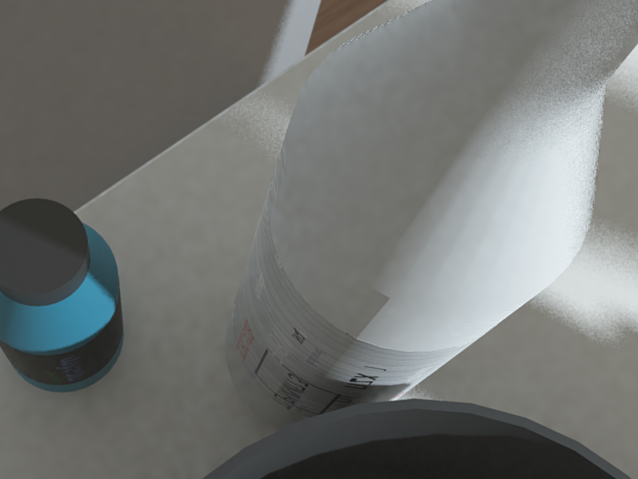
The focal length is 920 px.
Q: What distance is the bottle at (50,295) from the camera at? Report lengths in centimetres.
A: 27.3cm
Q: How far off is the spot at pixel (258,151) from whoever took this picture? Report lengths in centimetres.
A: 41.6cm
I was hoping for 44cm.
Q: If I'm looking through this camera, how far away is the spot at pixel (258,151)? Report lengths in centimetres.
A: 41.6cm
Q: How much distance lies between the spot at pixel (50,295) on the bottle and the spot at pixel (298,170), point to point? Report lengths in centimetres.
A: 10.5cm
